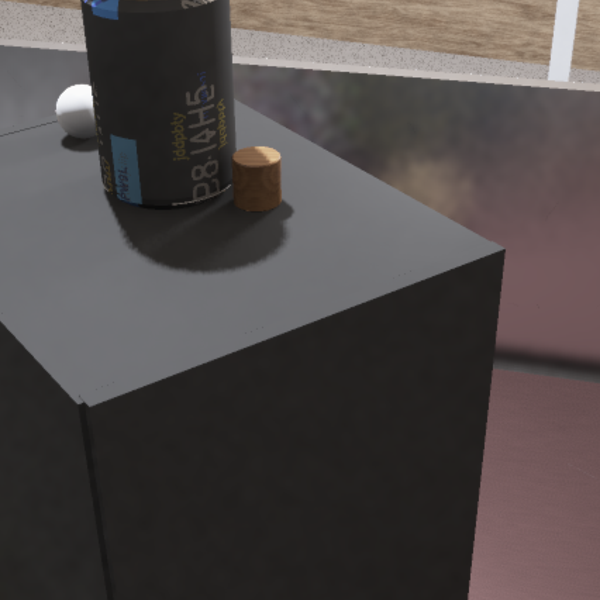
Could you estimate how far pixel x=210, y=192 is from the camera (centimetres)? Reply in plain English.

Around 74 centimetres.

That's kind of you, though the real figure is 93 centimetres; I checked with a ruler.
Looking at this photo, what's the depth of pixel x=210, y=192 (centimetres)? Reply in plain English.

It's 93 centimetres away.

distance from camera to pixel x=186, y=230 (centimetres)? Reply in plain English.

90 centimetres from the camera.

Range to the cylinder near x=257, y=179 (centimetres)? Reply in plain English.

That's 91 centimetres.

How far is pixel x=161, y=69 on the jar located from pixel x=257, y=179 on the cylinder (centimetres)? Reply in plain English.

Straight line: 11 centimetres.

